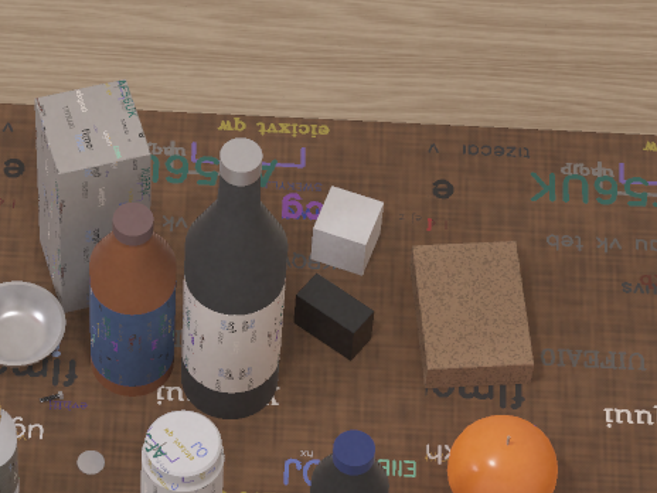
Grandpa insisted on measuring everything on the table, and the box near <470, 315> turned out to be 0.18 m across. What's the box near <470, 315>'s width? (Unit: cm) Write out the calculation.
True span = 18.0 cm, as given
There's nothing to calculate: the width is 18.0 cm.
